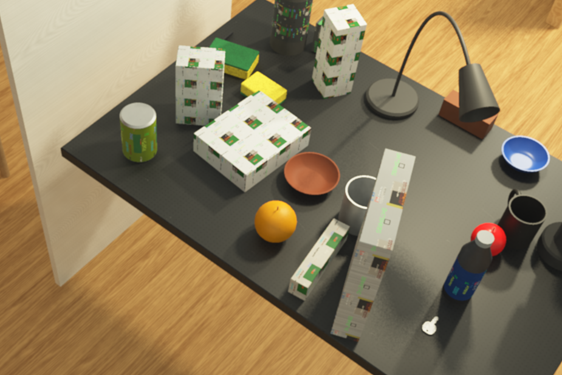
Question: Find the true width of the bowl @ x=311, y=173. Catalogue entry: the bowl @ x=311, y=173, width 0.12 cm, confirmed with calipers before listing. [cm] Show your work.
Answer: 0.12 cm can't be right, so I'll go by the picture.
Depth: about 169.1 cm
Opposite edges: (284, 173), (339, 173)
Span in pixels = 339 - 284 = 55 px
Focal length: about 800 px
Real span = depth * span in pixels / focal length = 169.1 * 55 / 800 = 11.6 cm
